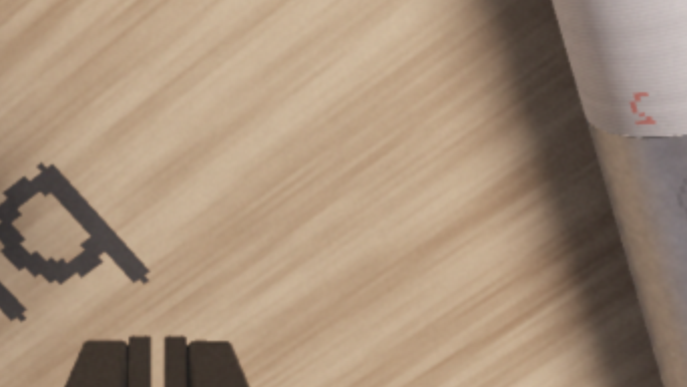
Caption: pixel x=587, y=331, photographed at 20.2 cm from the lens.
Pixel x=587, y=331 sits 20.2 cm from the camera.
